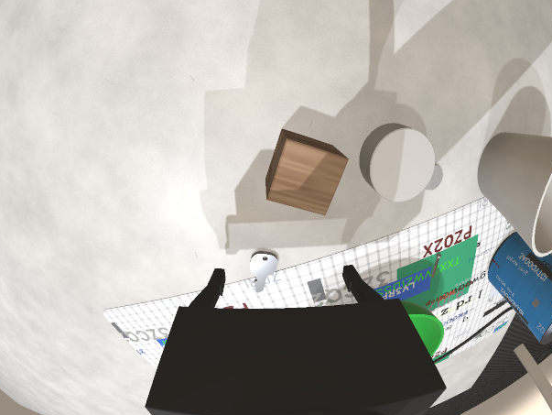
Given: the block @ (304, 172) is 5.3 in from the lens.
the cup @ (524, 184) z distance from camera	4.6 in.
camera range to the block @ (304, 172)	5.3 in.
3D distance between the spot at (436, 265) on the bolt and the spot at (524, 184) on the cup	4.5 in.
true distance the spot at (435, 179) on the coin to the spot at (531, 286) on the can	6 in.
